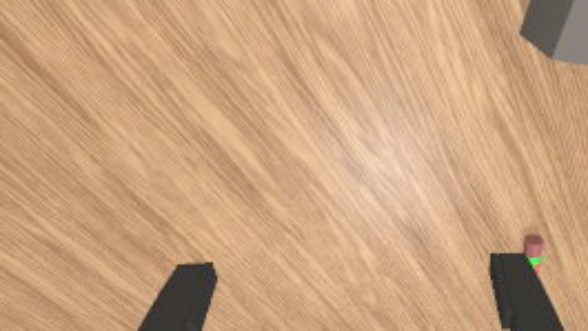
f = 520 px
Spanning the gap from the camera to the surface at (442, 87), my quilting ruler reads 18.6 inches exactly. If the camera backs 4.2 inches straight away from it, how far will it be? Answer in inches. 22.8 inches
